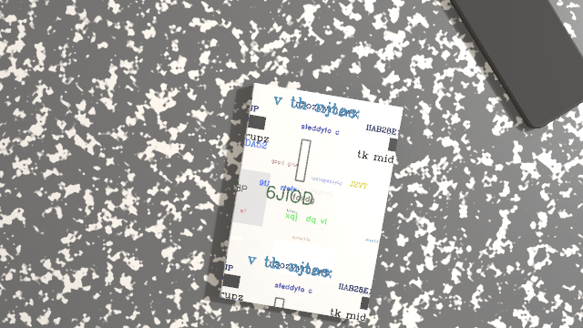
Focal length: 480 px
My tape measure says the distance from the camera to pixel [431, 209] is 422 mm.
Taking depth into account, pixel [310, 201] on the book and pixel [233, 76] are 127 mm apart.
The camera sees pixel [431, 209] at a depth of 422 mm.
